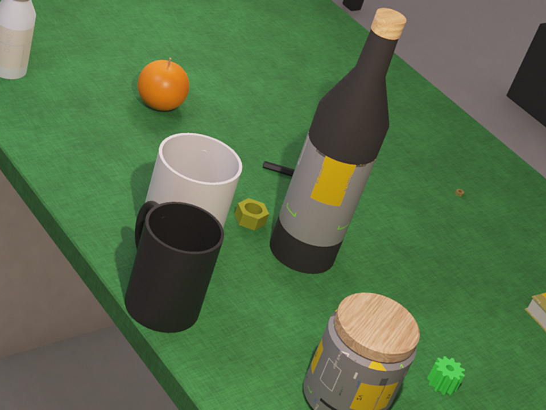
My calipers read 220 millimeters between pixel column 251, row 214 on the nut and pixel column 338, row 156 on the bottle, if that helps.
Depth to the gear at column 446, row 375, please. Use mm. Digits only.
1502
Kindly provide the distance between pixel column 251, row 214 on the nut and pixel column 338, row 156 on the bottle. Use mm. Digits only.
220
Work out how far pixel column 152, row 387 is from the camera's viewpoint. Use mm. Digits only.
2831
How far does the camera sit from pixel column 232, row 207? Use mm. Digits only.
1722
